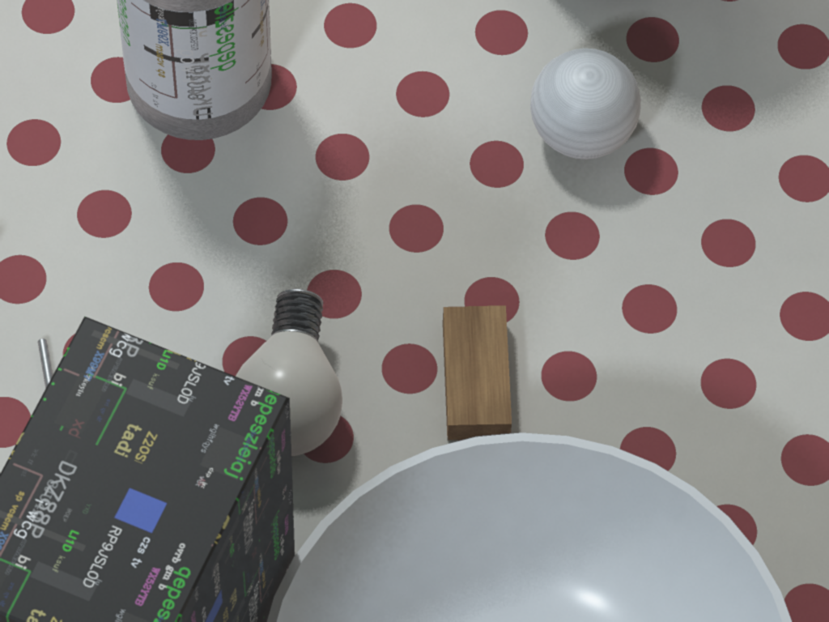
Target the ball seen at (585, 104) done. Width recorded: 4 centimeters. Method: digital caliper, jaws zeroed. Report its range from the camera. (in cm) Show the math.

Physical size: about 4.0 cm (your figure)
Endpoints: (533, 121), (637, 86)
Size in the image = sqrt((637 - 533)^2 + (121 - 86)^2) = 110 px
Focal length: about 3300 px
Distance from the camera = focal length * physical size / size in the image = 3300 * 4.0 / 110 = 120.0 cm
